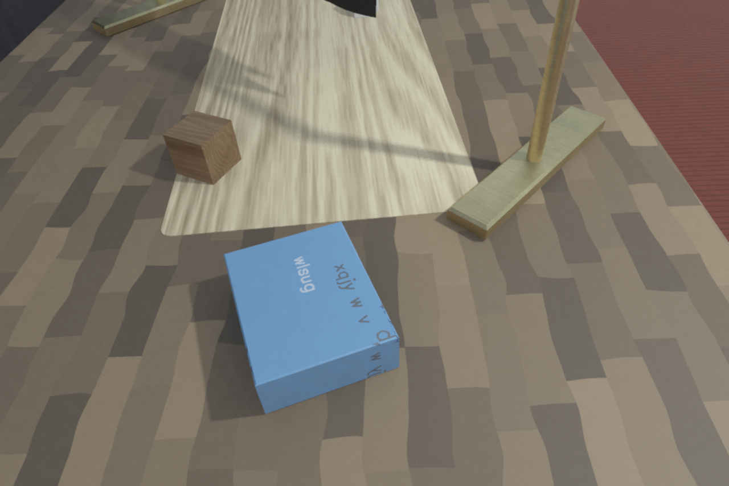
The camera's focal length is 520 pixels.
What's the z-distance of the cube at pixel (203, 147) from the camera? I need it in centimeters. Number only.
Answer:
35.7
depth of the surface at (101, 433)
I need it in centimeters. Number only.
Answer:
24.9
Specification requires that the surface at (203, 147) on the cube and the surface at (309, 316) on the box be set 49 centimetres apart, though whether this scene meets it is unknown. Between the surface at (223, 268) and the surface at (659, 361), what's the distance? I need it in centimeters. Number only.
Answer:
24.5
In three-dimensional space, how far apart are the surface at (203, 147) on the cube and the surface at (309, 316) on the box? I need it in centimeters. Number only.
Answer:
16.4
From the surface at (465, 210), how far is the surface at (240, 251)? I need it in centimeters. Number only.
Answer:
14
